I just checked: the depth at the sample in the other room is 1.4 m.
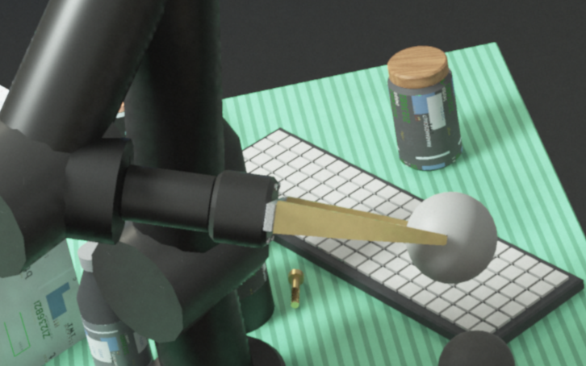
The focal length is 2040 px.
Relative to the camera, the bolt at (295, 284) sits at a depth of 1.93 m.
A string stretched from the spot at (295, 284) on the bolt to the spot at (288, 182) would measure 0.17 m.
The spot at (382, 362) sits 1.83 m from the camera.
